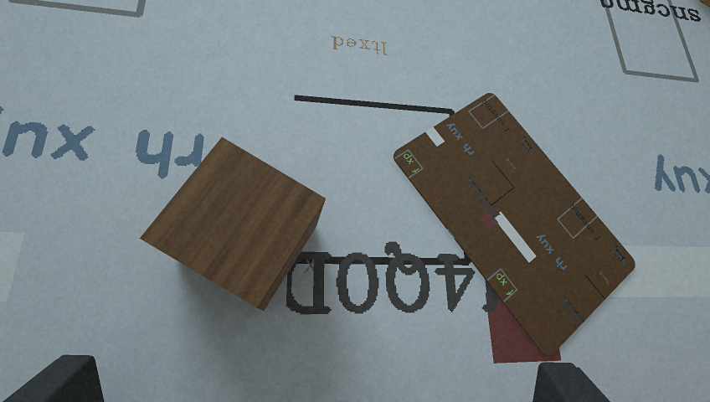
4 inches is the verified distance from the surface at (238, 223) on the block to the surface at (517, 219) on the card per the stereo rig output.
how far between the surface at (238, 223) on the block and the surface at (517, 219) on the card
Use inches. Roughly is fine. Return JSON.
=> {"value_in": 4}
